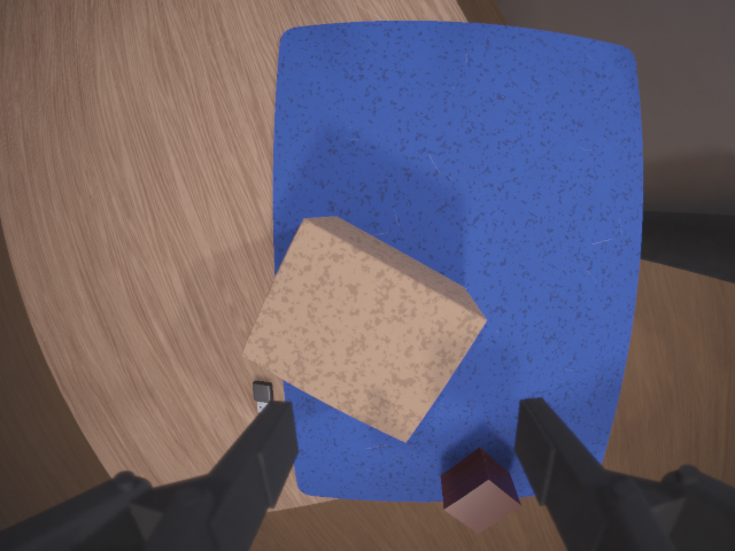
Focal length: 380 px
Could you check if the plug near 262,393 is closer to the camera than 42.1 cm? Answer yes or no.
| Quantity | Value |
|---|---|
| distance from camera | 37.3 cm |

yes

